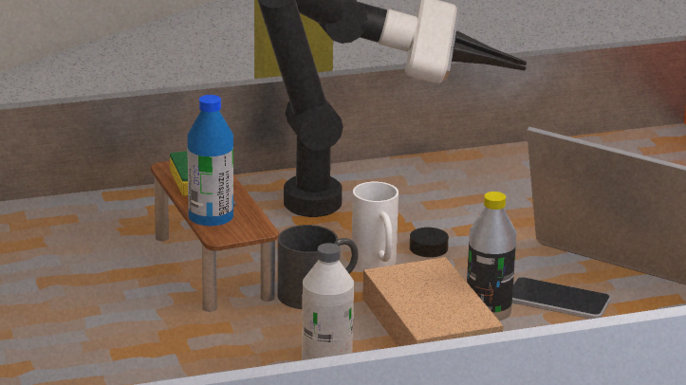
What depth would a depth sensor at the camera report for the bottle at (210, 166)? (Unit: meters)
2.78 meters
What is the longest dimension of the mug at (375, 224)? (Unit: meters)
0.13 meters
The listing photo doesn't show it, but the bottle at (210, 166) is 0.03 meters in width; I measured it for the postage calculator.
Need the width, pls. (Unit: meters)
0.03 meters
